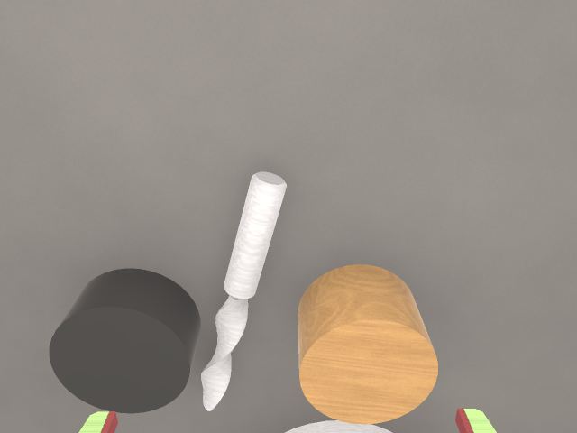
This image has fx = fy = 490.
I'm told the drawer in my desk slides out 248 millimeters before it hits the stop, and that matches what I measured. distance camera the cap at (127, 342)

169 millimeters.

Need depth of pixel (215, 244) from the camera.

Looks like 179 millimeters.

